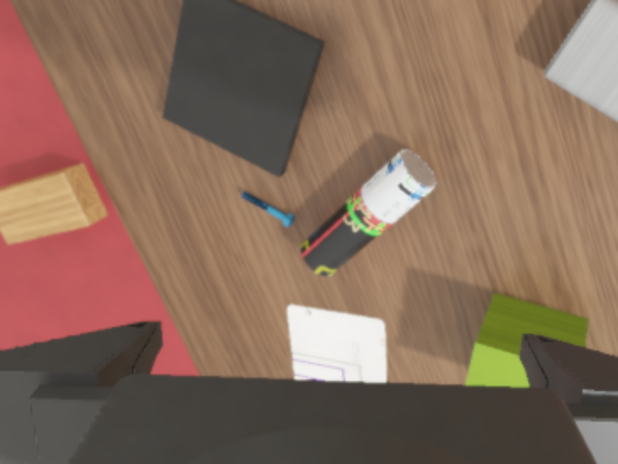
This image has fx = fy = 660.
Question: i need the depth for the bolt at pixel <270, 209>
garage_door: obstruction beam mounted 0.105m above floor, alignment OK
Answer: Around 0.324m

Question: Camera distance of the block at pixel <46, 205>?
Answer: Around 0.375m

